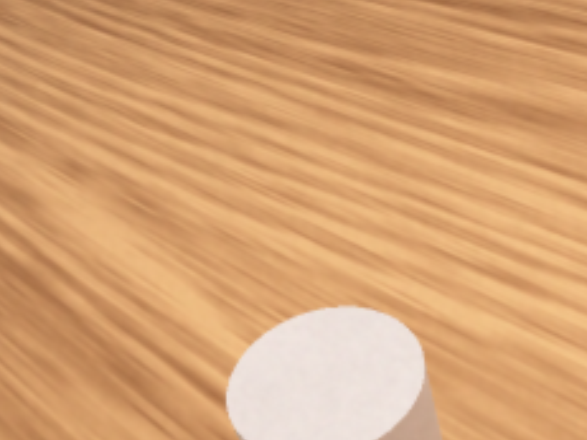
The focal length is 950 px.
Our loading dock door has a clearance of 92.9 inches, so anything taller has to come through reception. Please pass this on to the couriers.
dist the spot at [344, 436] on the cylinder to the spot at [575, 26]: 12.8 inches
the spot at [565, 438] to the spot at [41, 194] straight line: 11.9 inches
